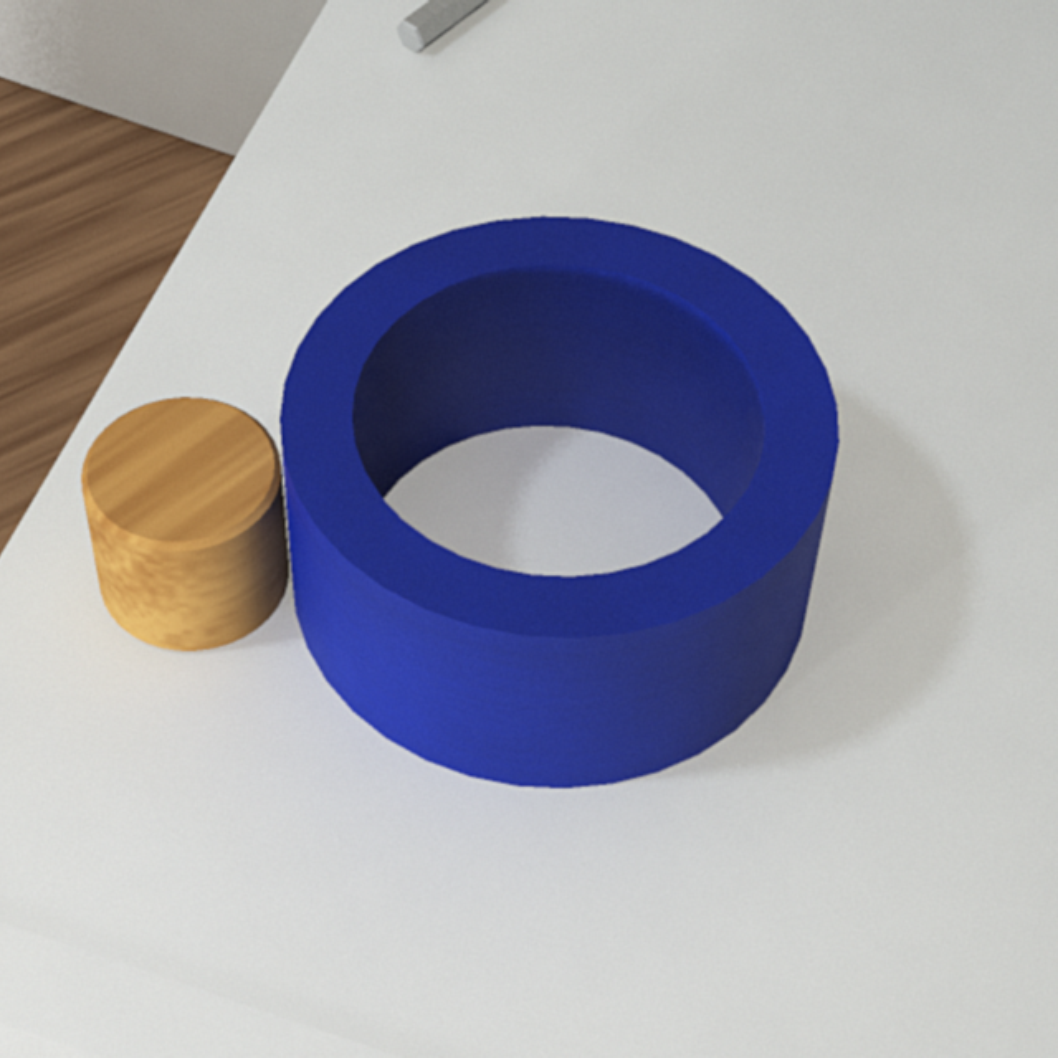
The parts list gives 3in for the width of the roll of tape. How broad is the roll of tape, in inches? 3in.
